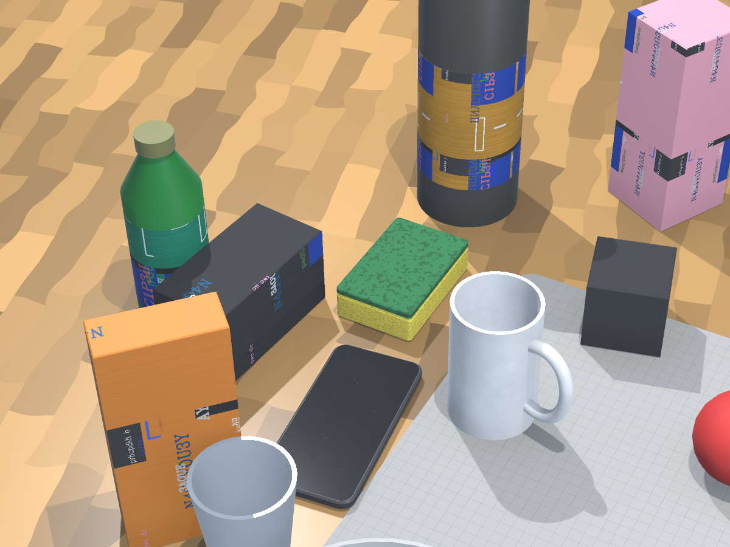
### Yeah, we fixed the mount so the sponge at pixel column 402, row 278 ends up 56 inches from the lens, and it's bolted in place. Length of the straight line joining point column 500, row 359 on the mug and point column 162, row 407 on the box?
11.7 inches

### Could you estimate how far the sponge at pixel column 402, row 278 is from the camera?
56 inches

